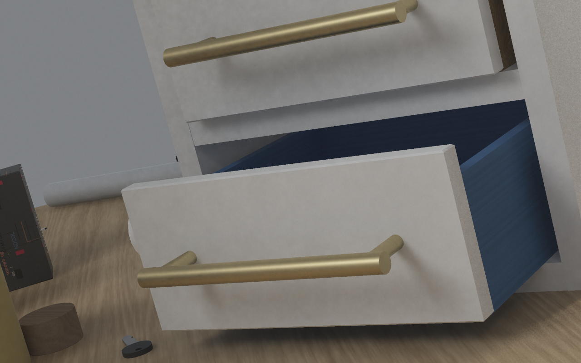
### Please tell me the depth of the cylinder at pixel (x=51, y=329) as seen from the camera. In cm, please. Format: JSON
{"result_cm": 79.8}

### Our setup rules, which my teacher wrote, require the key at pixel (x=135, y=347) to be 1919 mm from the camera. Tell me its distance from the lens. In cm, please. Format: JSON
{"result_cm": 75.6}

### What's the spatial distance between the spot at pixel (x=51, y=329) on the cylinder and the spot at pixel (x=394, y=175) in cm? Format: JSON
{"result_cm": 29.7}

